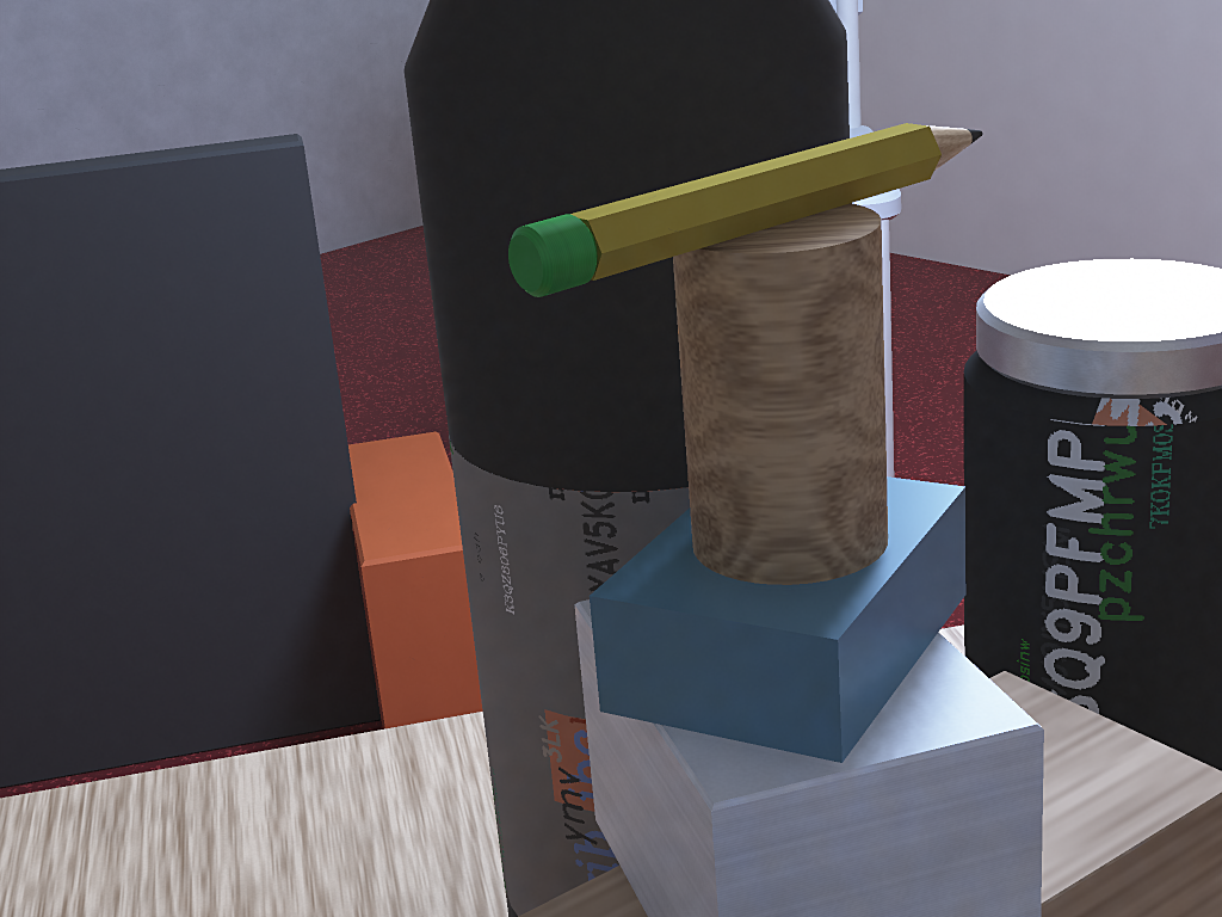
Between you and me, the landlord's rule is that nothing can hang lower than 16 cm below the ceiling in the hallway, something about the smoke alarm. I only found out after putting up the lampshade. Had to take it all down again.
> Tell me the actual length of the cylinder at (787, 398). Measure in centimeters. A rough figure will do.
6 cm
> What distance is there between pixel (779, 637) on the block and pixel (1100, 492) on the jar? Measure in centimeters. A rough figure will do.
20 cm
